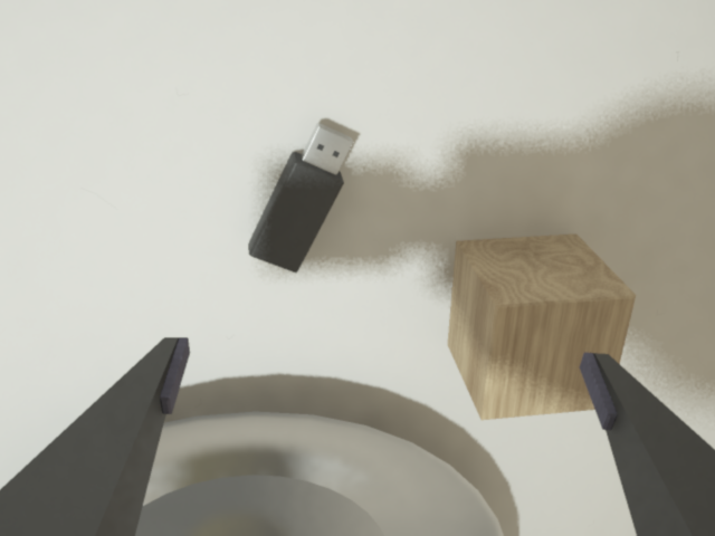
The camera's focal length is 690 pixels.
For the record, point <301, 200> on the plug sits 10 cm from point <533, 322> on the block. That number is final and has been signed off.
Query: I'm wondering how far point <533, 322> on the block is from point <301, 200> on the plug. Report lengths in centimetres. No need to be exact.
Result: 10 cm.
